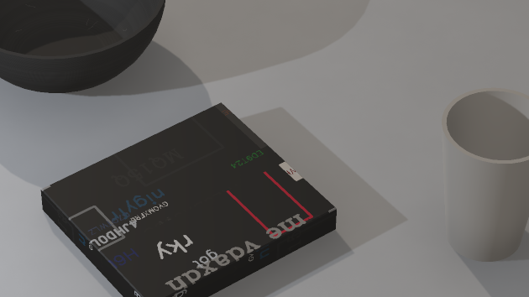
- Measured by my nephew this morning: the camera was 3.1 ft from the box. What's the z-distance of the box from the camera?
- 3.1 ft
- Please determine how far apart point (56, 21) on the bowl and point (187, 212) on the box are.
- 0.6 ft
